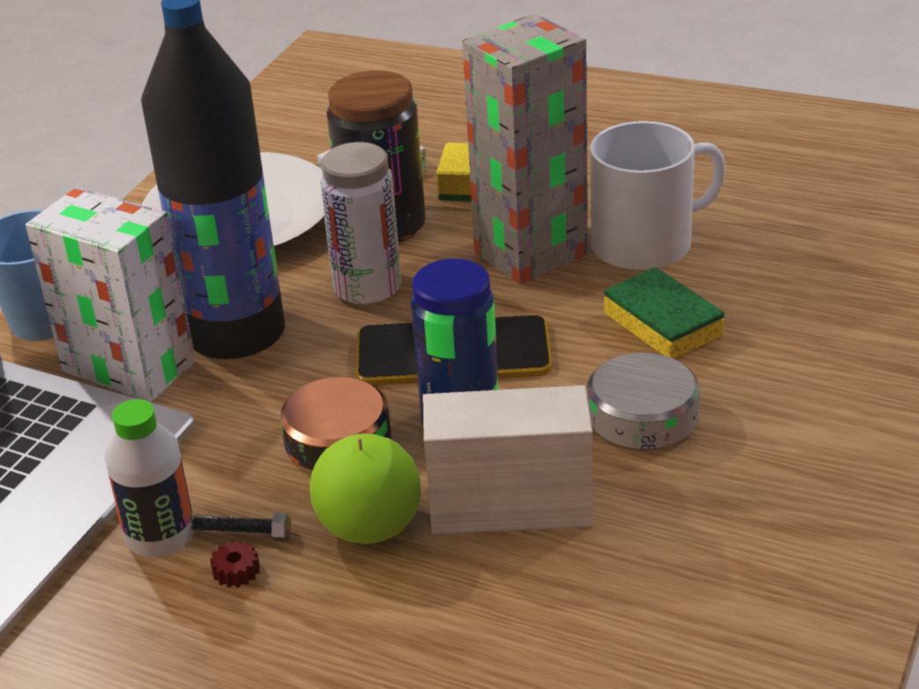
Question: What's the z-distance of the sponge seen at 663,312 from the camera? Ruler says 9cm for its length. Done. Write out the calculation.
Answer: Physical size = 9.0 cm (from the question)
Endpoints: (618, 283), (707, 342)
Size in pixels = sqrt((707 - 618)^2 + (342 - 283)^2) = 107 px
Focal length ≈ 1600 px
Distance = focal length * physical size / size in pixels = 1600 * 9.0 / 107 = 134.6 cm
